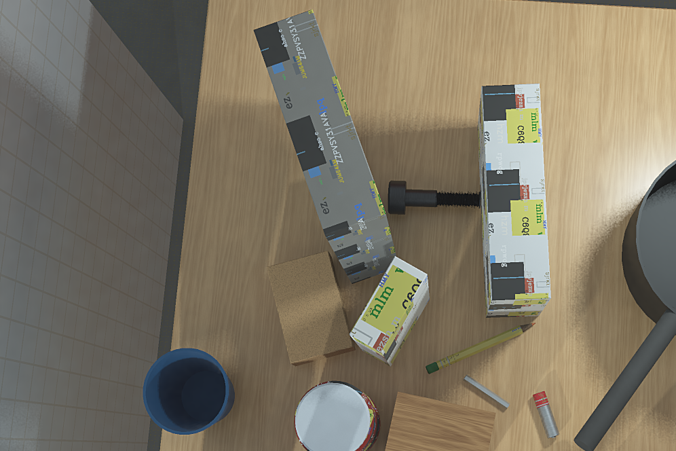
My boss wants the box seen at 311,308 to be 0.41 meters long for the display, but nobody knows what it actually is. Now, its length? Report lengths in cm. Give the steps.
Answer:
Depth ≈ 123.4 cm
Opposite edges: (297, 258), (323, 358)
Size in pixels = √((323 - 297)² + (358 - 258)²) = 103 px
Focal length ≈ 1130 px
True size = depth × size in pixels / focal length = 123.4 × 103 / 1130 = 11.2 cm
